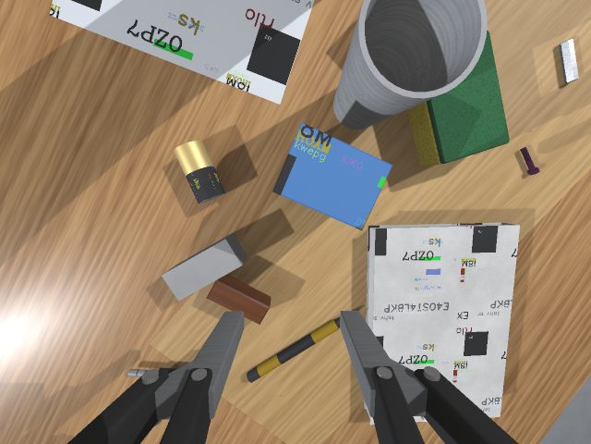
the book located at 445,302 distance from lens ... 24 cm
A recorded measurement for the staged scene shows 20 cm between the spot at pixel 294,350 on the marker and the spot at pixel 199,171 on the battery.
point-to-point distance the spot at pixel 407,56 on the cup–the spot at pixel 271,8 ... 13 cm
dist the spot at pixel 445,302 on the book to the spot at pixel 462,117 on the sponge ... 17 cm
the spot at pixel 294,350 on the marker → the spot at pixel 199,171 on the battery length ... 20 cm
